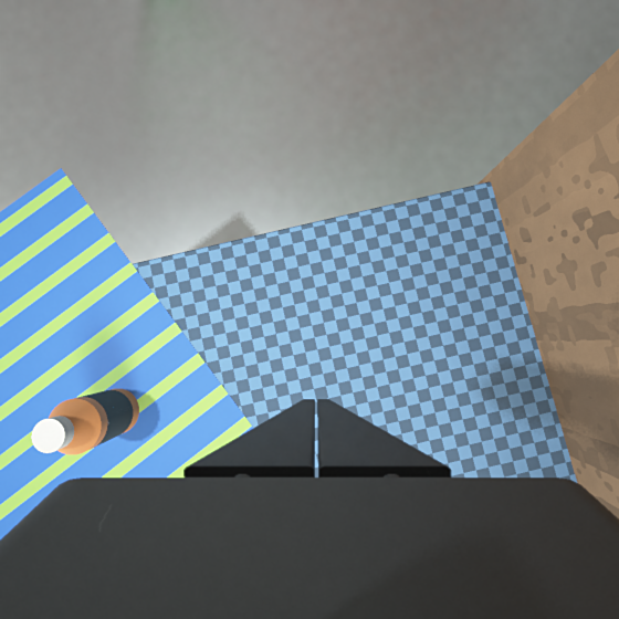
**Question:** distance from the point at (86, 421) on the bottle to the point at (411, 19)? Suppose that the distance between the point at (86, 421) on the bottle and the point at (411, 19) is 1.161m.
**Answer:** 1.161m

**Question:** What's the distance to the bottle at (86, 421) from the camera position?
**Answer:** 0.286m

